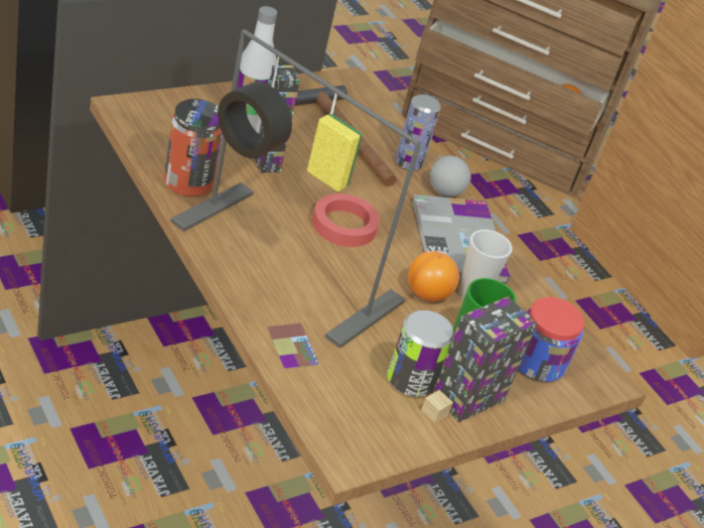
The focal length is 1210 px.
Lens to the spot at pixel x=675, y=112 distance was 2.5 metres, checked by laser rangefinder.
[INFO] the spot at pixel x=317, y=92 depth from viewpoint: 1.88 metres
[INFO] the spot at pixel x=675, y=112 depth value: 2.5 metres
